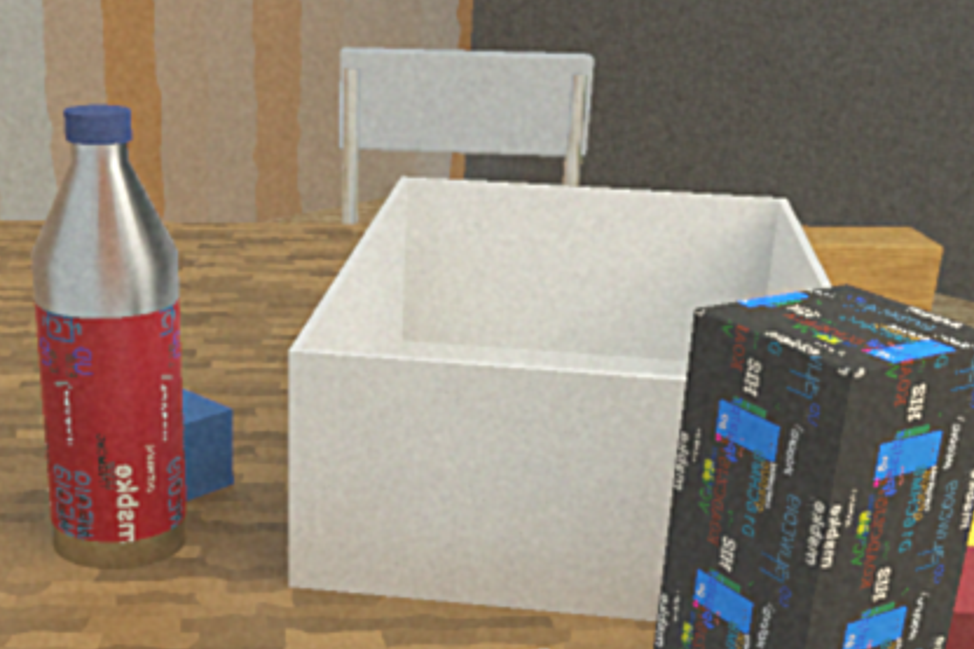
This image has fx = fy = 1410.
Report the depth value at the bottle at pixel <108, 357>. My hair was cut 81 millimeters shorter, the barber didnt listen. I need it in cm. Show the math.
Physical size ≈ 6.5 cm
Edge pixels: (38, 340), (178, 333)
Apparent size = sqrt((178 - 38)^2 + (340 - 333)^2) = 140 px
Depth = focal length * physical size / apparent size = 1410 * 6.5 / 140 = 65.5 cm
